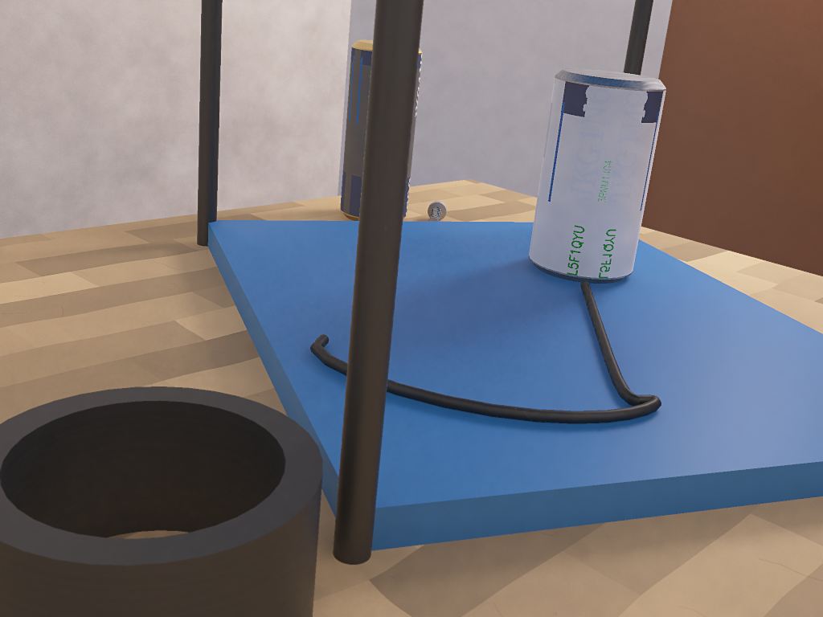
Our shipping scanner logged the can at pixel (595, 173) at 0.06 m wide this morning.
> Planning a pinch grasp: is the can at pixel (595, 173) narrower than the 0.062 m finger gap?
yes
